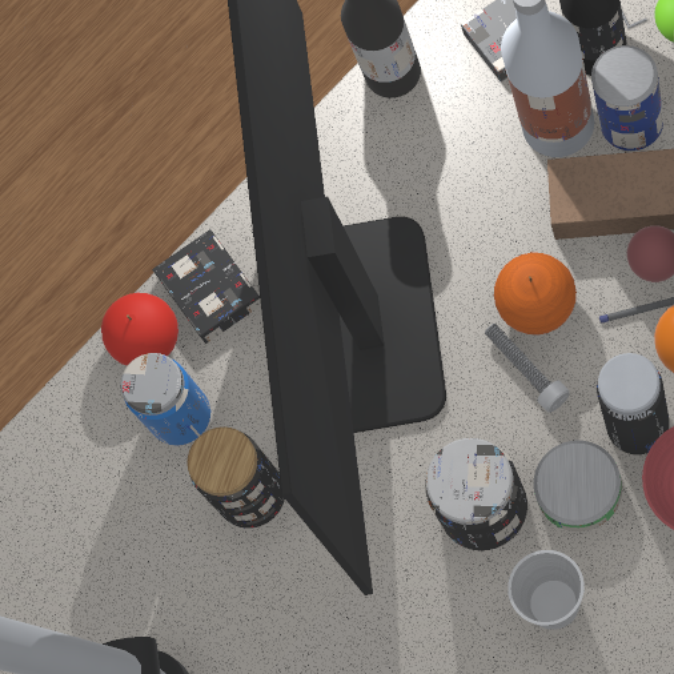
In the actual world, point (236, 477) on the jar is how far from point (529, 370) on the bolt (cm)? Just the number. 31
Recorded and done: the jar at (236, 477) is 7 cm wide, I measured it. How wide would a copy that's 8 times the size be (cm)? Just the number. 56
